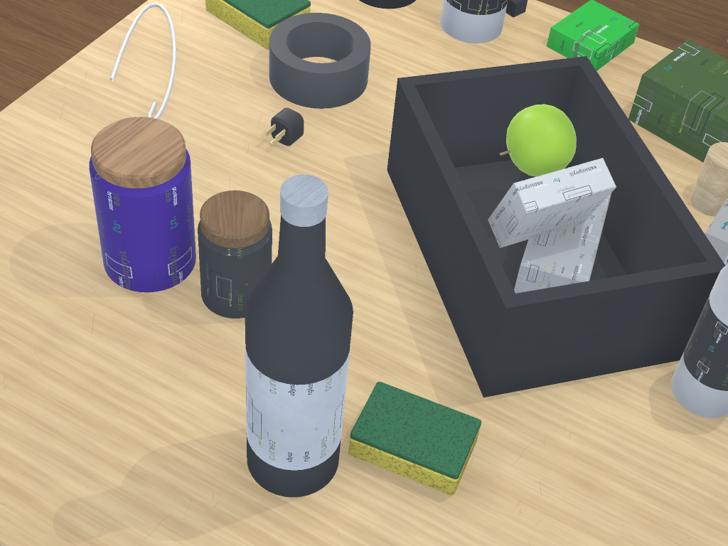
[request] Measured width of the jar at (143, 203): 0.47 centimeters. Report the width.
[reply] It looks closer to 8.3 centimeters, so I'd double-check that 0.47 centimeters.
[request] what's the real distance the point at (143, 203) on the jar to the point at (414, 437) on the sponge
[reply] around 29.9 centimeters
